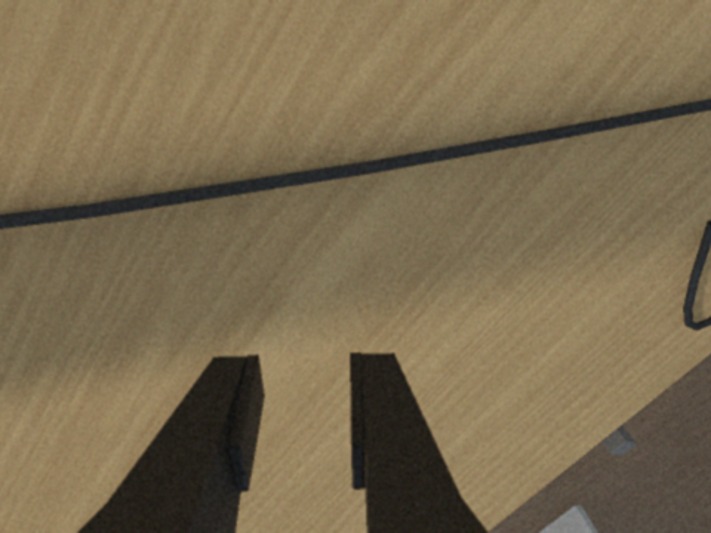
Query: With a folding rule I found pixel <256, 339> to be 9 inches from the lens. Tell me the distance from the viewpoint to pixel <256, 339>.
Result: 9 inches.
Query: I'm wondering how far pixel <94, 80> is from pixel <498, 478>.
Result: 14 inches.
